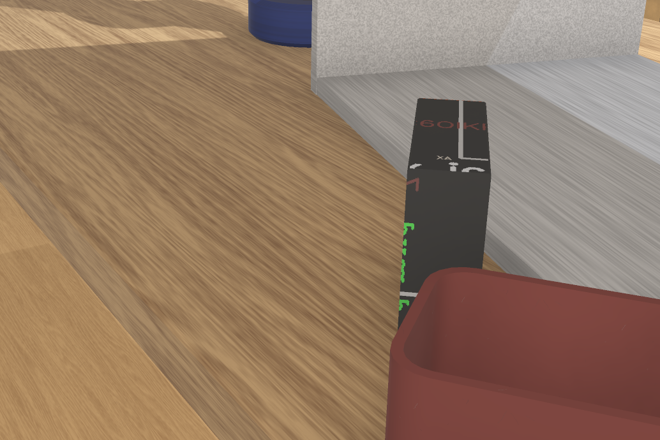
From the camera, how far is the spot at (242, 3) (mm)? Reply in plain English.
Estimated at 939 mm.
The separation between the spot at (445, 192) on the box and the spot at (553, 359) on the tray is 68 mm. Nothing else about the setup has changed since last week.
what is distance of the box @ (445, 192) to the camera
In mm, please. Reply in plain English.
It's 344 mm away.
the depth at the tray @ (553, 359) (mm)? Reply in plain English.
333 mm from the camera.
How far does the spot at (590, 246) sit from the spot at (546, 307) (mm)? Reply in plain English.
121 mm
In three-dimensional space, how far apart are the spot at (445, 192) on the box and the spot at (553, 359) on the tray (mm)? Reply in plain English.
From what you told me, 68 mm.
